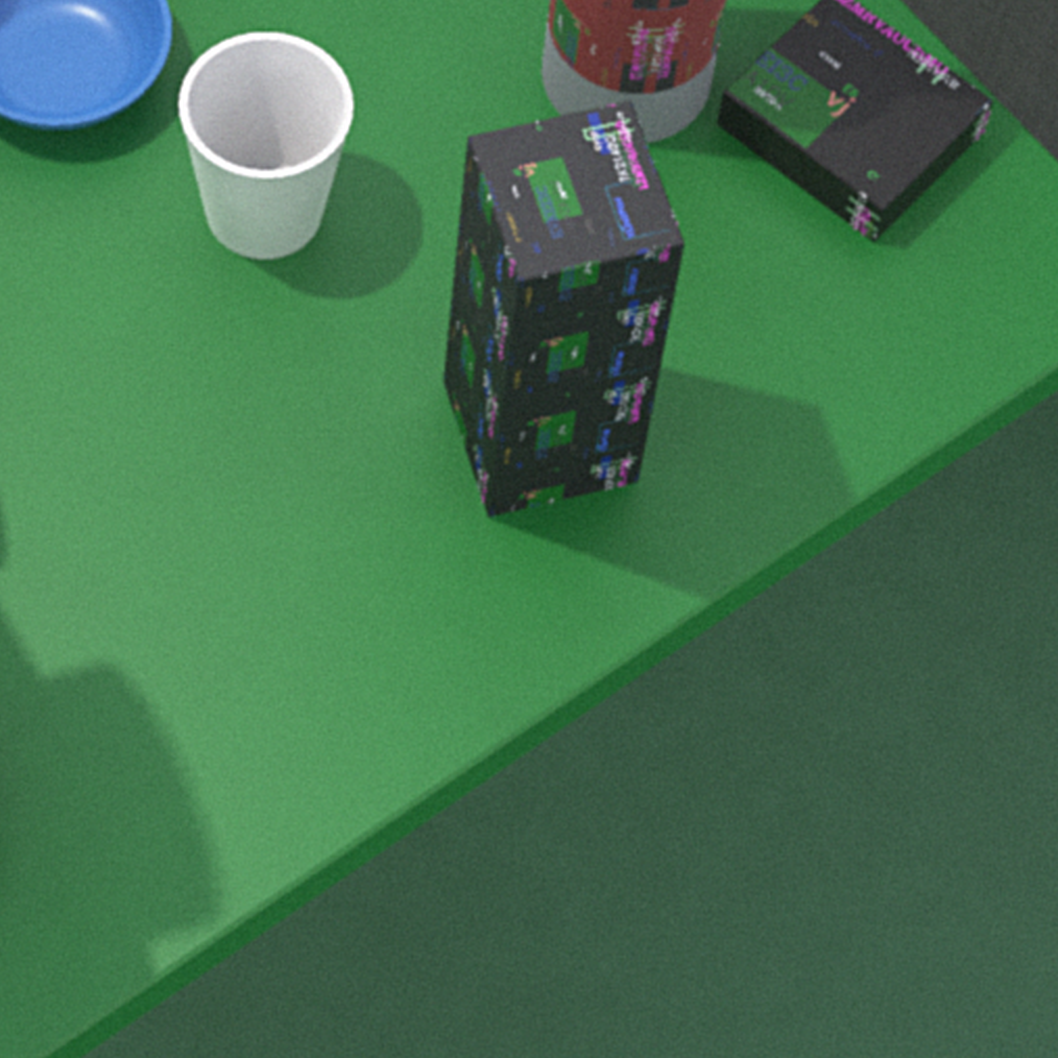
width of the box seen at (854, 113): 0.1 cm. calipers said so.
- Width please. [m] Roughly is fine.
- It looks closer to 0.1 m, so I'd double-check that 0.1 cm.
